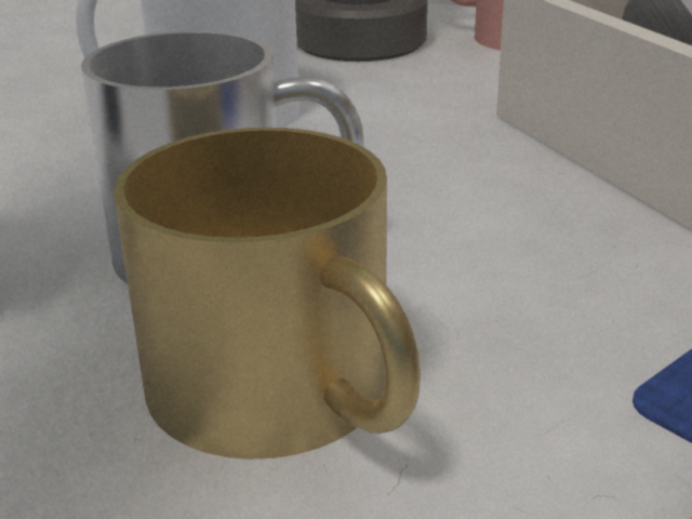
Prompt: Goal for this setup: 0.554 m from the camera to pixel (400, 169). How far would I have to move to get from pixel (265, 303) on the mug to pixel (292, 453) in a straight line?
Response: 0.058 m.

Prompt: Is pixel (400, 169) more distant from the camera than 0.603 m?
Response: No.

